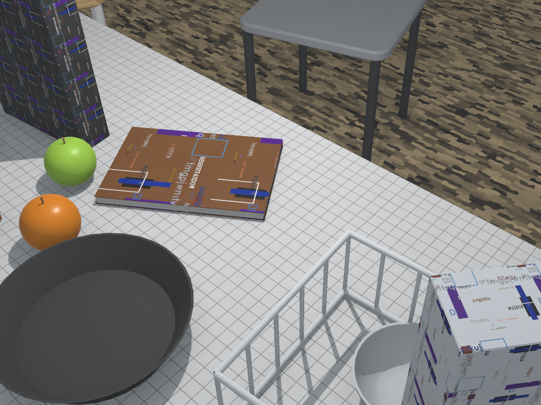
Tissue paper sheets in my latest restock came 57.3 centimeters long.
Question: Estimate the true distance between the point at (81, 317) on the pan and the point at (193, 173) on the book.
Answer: 27.7 centimeters

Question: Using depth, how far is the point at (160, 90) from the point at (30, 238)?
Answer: 41.7 centimeters

